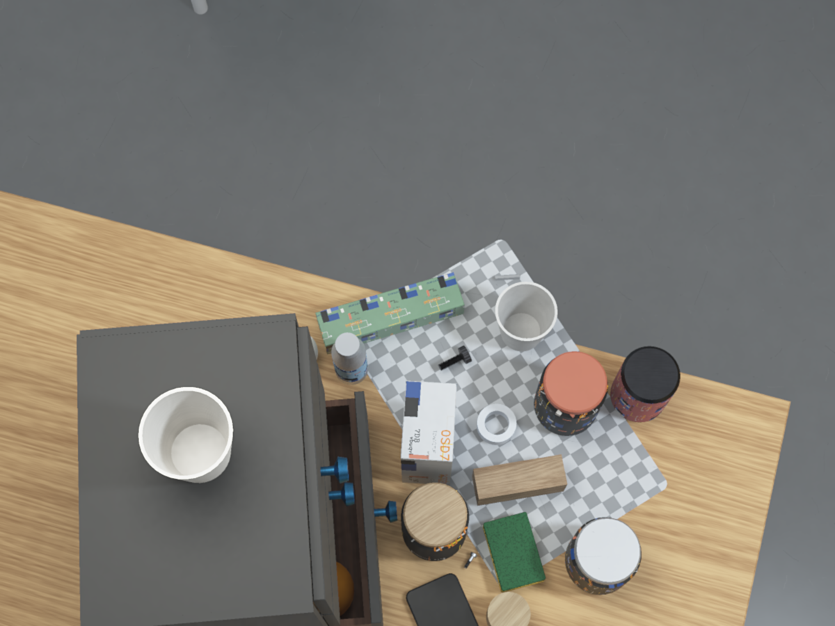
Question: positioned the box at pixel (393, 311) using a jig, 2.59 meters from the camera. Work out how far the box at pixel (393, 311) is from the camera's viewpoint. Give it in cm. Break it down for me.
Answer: Depth ≈ 259.0 cm, as given
No estimate is needed, so the answer is 259.0 cm.
